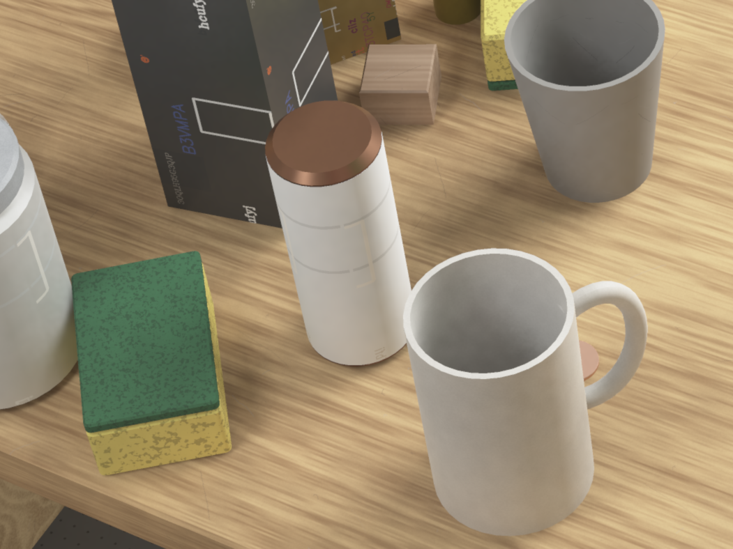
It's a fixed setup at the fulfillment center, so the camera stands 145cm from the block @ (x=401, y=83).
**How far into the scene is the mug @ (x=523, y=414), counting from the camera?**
122cm

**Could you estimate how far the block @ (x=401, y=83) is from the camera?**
145cm

